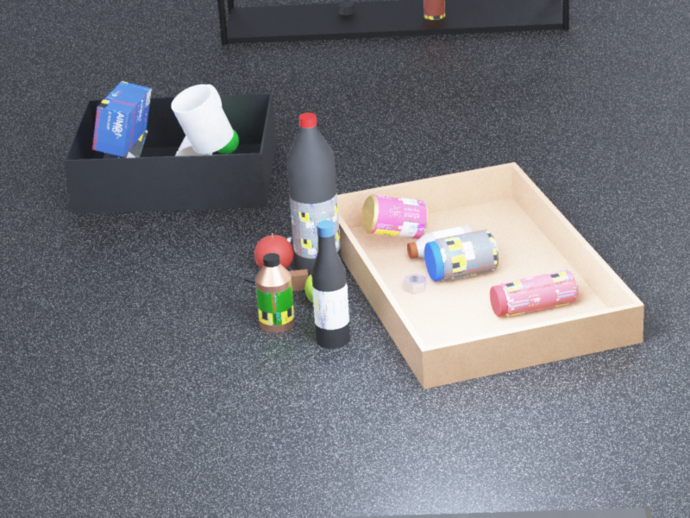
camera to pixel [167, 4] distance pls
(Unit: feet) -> 15ft
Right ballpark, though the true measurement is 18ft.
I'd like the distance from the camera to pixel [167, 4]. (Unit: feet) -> 18ft
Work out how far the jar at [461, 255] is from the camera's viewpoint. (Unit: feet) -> 12.5ft
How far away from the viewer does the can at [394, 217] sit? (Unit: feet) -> 12.8ft
